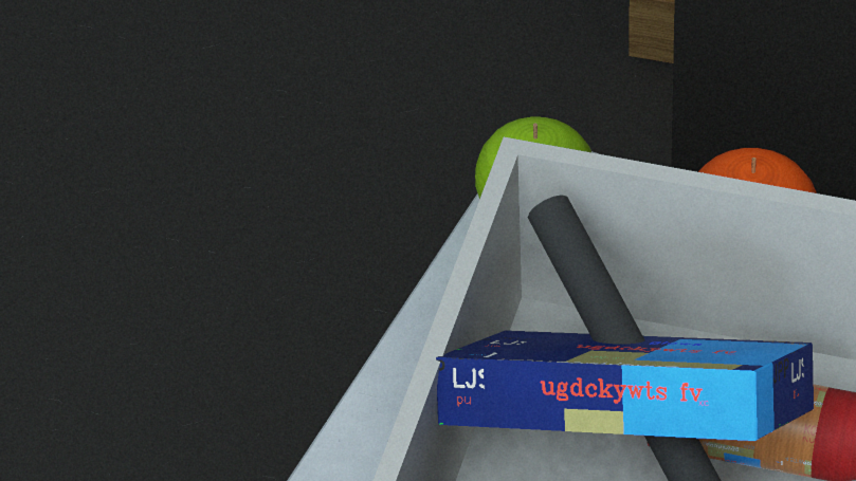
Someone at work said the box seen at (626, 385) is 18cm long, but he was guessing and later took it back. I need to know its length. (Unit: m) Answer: 0.2 m
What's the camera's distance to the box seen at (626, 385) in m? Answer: 1.82 m
